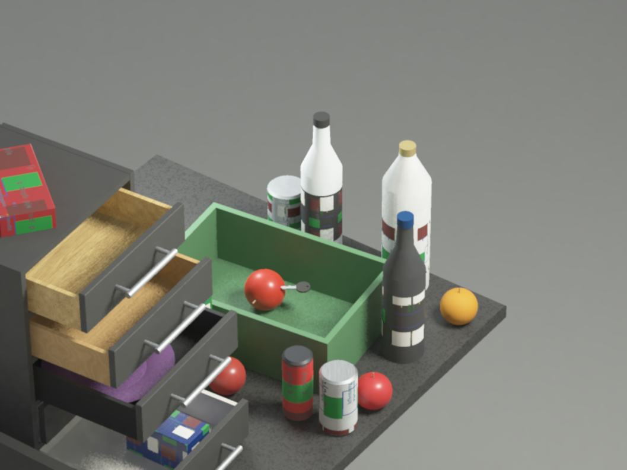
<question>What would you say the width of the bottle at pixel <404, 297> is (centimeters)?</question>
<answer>Roughly 7 cm.</answer>
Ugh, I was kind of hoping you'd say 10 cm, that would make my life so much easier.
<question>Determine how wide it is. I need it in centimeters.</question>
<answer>Roughly 7 cm.</answer>
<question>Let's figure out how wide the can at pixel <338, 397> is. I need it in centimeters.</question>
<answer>Roughly 7 cm.</answer>
